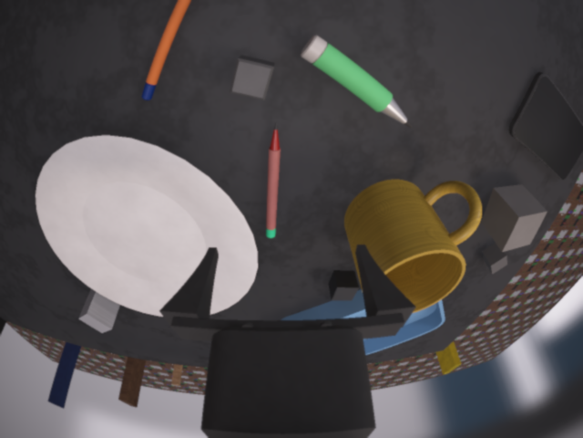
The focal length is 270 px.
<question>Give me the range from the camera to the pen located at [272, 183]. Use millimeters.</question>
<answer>about 208 mm</answer>
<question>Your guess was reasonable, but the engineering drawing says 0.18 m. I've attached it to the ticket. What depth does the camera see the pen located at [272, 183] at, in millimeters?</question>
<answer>180 mm</answer>
